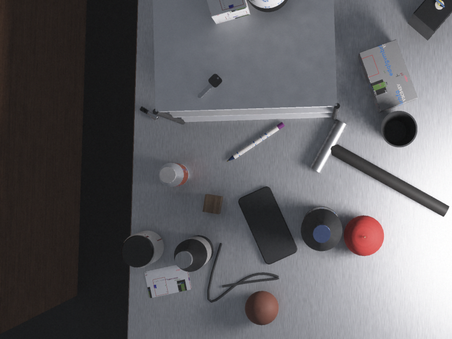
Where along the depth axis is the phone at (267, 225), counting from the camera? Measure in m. It's about 2 m away.
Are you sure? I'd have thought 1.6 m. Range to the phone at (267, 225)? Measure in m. Approximately 2 m.
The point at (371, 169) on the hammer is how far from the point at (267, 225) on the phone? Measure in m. approx 0.2 m
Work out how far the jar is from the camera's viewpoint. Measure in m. The camera is 1.9 m from the jar.
